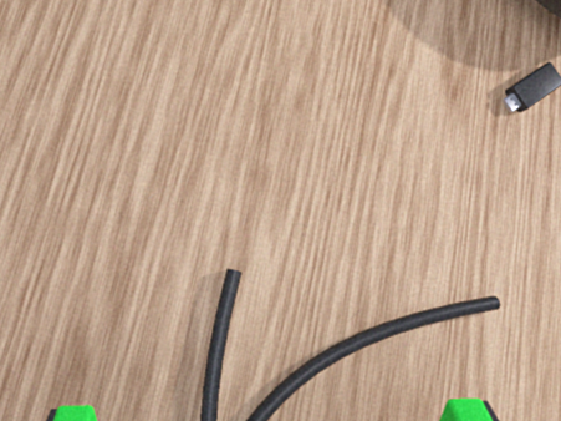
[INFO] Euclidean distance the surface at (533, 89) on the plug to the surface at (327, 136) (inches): 5
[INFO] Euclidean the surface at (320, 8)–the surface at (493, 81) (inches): 4
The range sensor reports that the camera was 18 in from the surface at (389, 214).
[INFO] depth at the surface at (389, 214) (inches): 18
